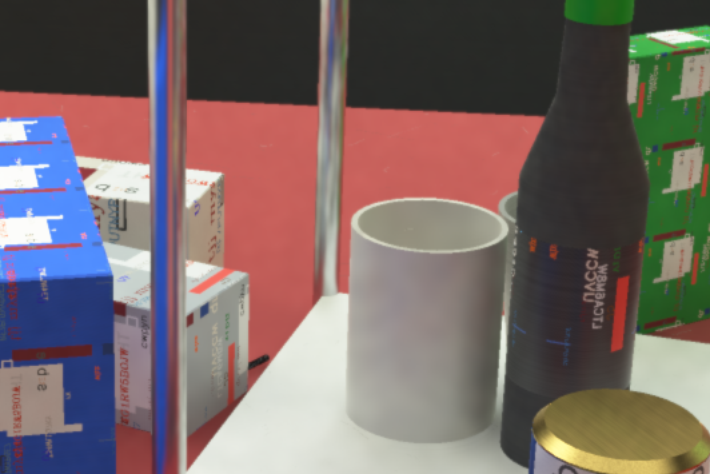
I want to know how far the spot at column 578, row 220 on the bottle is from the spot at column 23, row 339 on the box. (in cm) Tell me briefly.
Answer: approx 30.3 cm
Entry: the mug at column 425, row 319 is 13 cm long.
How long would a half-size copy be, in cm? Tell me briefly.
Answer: Going by the figure you gave, it's 6.5 cm.
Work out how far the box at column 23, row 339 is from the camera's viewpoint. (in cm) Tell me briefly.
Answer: 58.1 cm.
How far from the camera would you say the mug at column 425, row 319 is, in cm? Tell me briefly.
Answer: It's 86.1 cm away.
